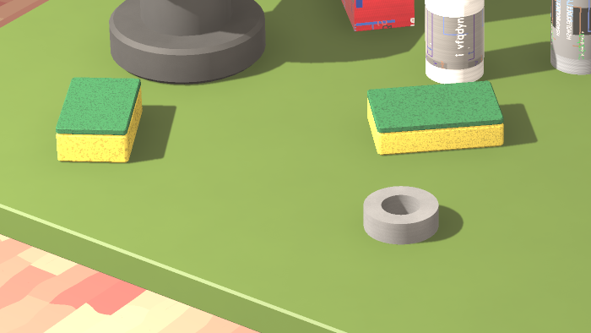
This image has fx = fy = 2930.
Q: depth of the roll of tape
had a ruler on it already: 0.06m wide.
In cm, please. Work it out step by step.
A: Physical size = 6.0 cm (given)
Edges: (363, 215), (438, 215)
Size in the image = 438 − 363 = 75 px
Depth = focal length × physical size ÷ size in the image = 2930 × 6.0 ÷ 75 = 234.4 cm
